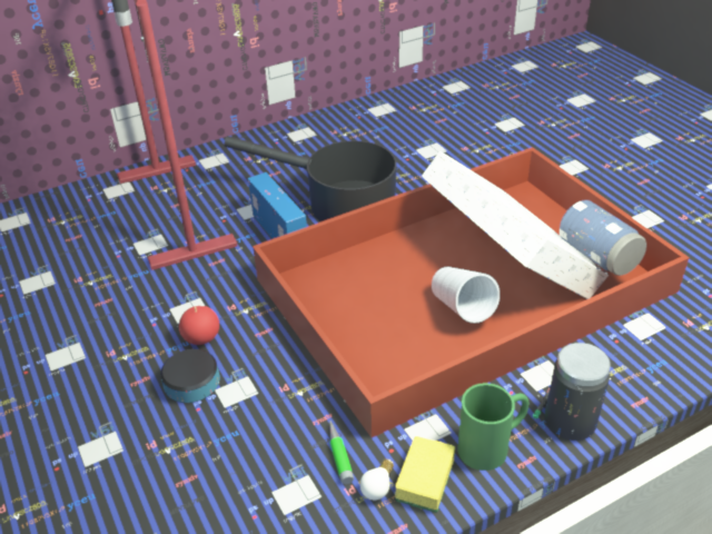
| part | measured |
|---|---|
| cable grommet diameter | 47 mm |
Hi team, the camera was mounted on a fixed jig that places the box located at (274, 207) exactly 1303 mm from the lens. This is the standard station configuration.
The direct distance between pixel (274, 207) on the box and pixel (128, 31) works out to 399 mm.
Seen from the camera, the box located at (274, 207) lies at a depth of 1303 mm.
